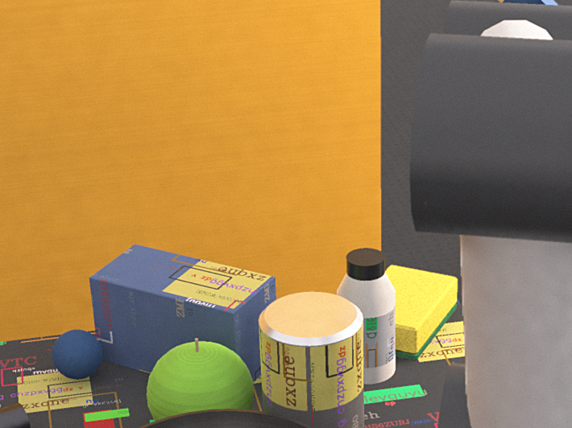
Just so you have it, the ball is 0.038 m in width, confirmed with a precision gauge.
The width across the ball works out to 0.038 m.
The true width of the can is 0.071 m.
